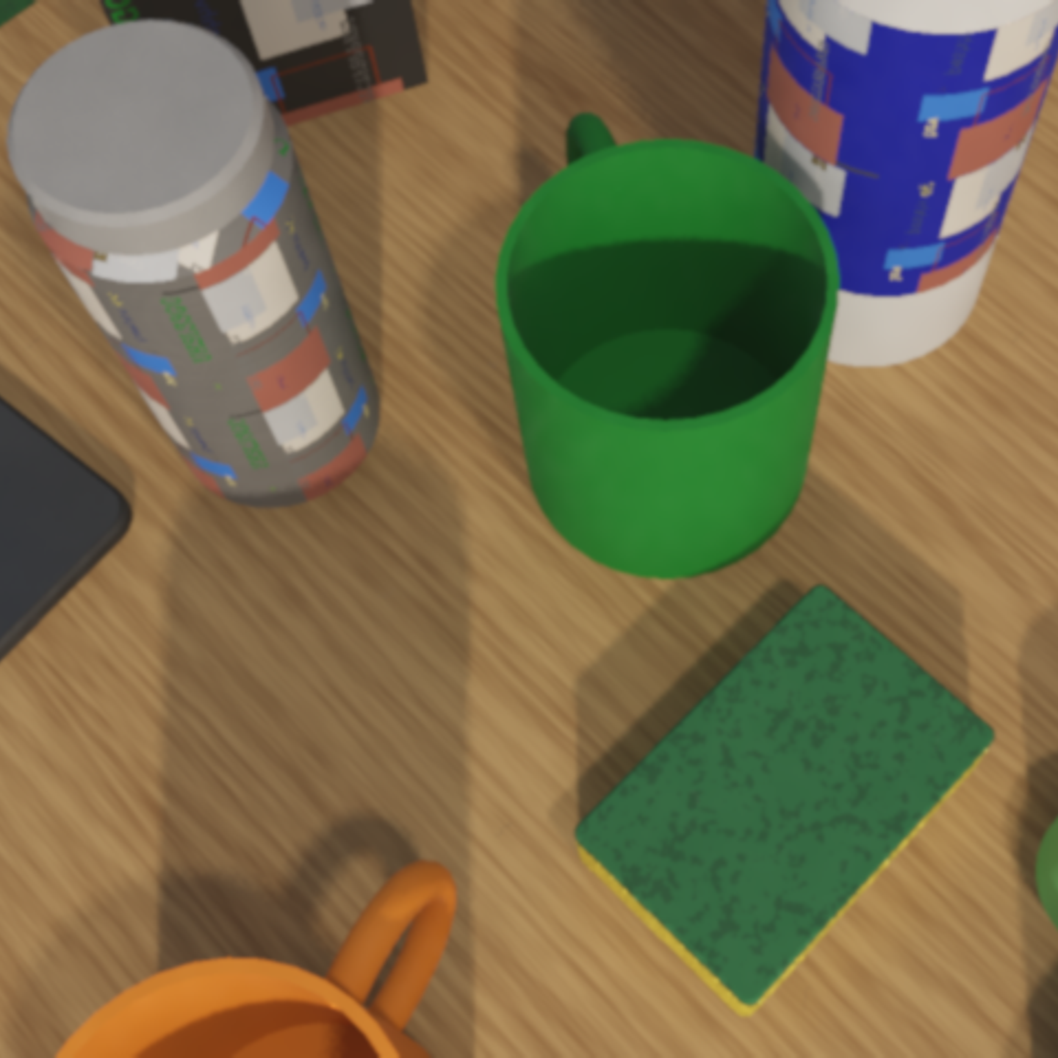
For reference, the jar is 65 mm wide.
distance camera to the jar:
380 mm.
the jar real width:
65 mm.
